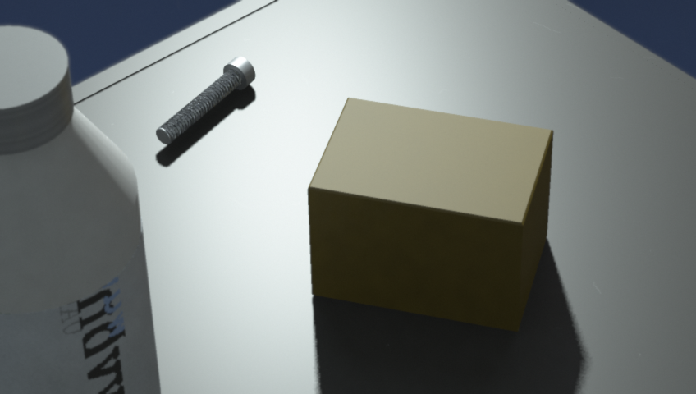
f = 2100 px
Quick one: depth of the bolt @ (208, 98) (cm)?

64cm.

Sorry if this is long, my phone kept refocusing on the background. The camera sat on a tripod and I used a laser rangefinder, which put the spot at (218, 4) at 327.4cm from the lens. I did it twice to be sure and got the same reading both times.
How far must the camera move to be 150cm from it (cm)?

177.4cm.

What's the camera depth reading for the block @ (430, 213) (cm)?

55.1cm.

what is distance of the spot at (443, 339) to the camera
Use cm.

57cm.

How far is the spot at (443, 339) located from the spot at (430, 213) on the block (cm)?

4cm.

